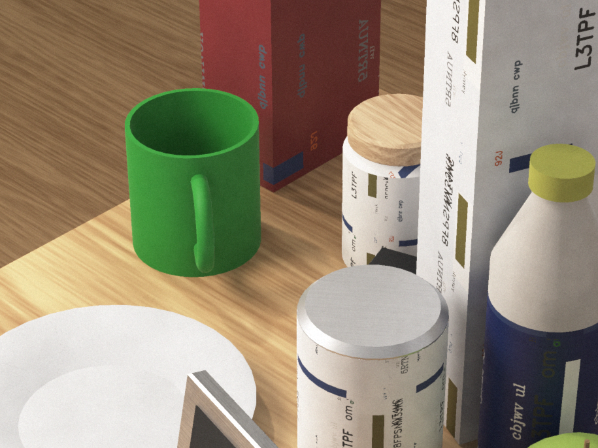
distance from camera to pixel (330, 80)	116.9cm
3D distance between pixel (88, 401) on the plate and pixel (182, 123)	20.8cm
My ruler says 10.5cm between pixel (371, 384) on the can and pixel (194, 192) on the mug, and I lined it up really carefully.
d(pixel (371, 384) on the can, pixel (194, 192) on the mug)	10.5cm
